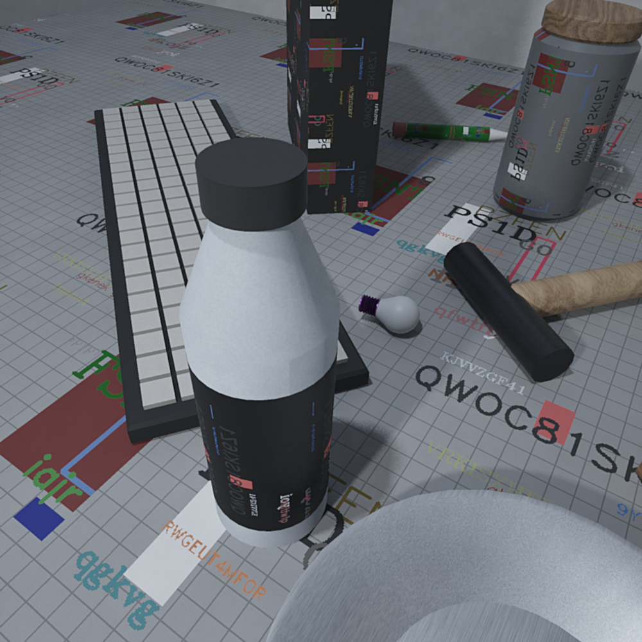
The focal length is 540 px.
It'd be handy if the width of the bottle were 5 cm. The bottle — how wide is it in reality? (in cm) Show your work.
Depth ≈ 17.2 cm
Edge pixels: (183, 337), (337, 347)
Size in the image = √((337 - 183)² + (347 - 337)²) = 154 px
Real size = depth × size in the image / focal length = 17.2 × 154 / 540 = 4.9 cm
